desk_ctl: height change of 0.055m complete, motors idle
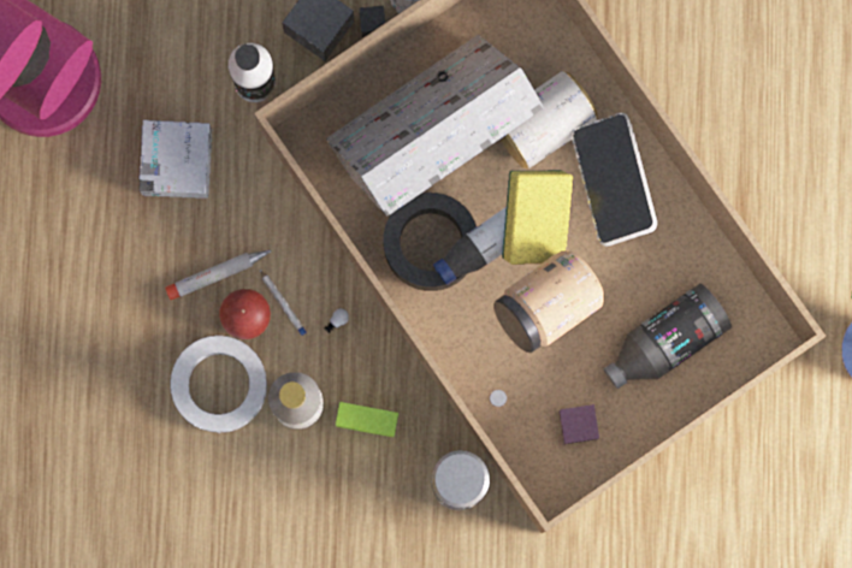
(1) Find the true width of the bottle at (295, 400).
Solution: 0.07m
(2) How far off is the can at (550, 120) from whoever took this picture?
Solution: 3.23m
